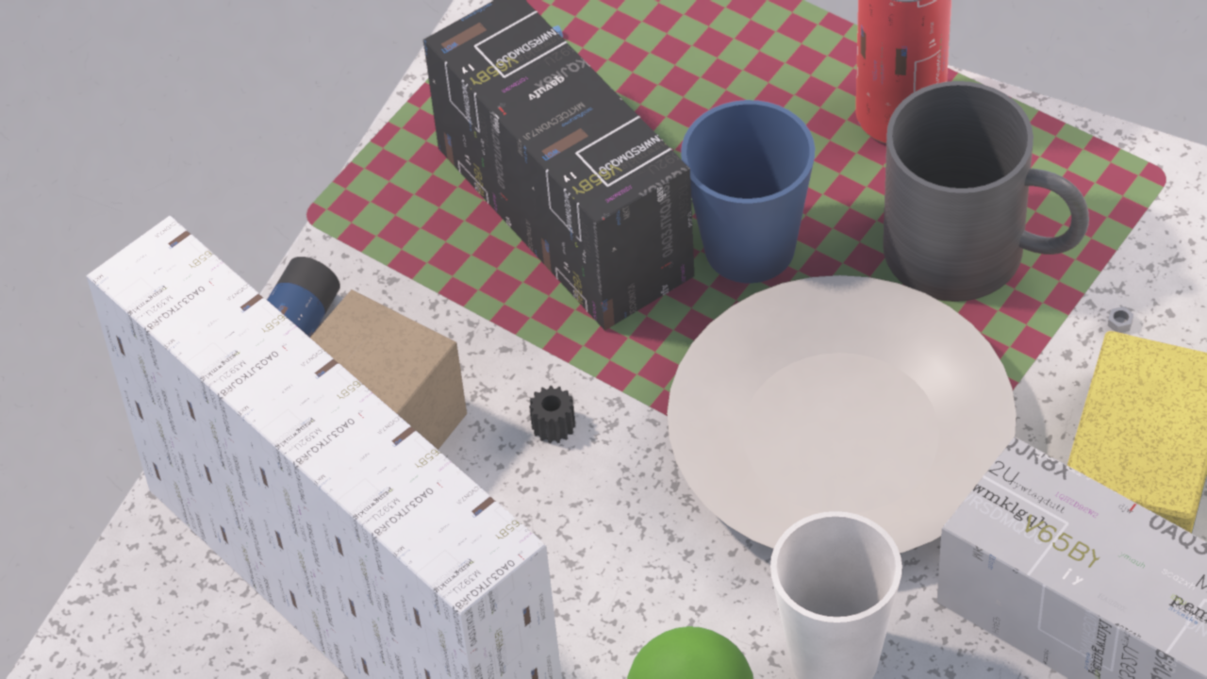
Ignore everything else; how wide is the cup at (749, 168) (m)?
Measured across, the cup at (749, 168) comes to 0.07 m.

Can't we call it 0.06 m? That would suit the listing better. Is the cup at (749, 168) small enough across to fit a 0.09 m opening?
yes

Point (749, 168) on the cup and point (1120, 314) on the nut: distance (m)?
The distance from point (749, 168) on the cup to point (1120, 314) on the nut is 0.23 m.

